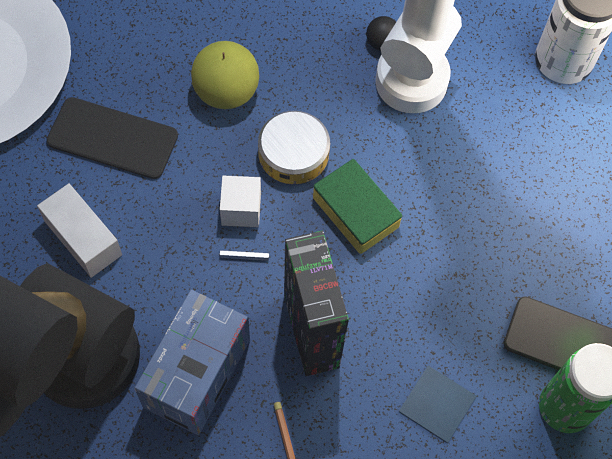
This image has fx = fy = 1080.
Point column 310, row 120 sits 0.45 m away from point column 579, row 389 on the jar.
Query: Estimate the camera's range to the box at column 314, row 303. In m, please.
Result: 1.048 m
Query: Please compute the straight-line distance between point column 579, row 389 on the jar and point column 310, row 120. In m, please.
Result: 0.45 m
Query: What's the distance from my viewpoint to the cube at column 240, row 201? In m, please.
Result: 1.225 m
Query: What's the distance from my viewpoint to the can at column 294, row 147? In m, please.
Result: 1.264 m
